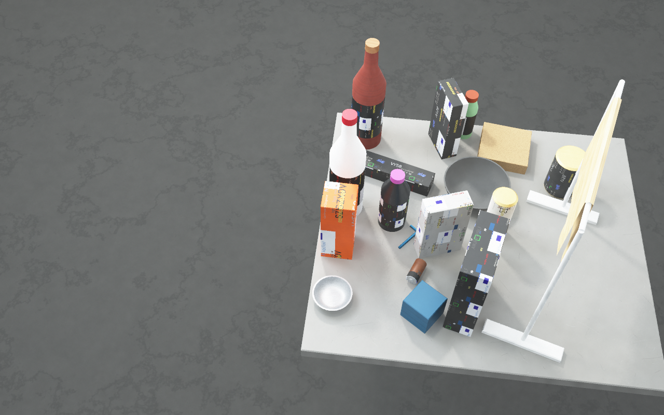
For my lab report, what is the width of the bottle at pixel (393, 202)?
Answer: Roughly 0.06 meters.
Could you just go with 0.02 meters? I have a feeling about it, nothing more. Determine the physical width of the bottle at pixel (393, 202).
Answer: Roughly 0.06 meters.
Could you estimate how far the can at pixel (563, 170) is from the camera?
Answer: Roughly 1.52 meters.
